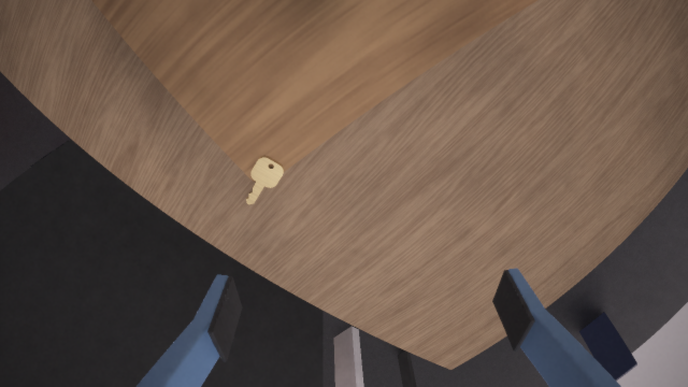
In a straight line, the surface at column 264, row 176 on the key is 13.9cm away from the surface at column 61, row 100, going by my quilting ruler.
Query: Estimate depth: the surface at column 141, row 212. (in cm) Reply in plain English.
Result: 40.9cm.
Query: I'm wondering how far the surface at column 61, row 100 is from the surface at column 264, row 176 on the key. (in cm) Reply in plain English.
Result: According to the information above, 13.9cm.
